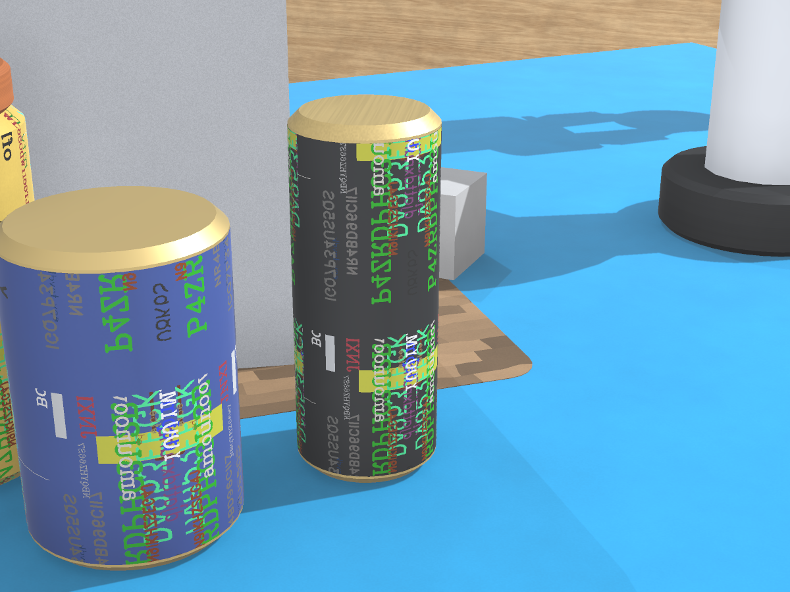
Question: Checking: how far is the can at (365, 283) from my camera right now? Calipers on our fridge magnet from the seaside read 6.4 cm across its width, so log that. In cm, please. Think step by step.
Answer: Actual size ≈ 5.2 cm
Edge pixels: (292, 288), (438, 288)
Apparent size = 438 - 292 = 146 px
Focal length ≈ 1220 px
Depth = focal length × actual size / apparent size = 1220 × 5.2 / 146 = 43.5 cm
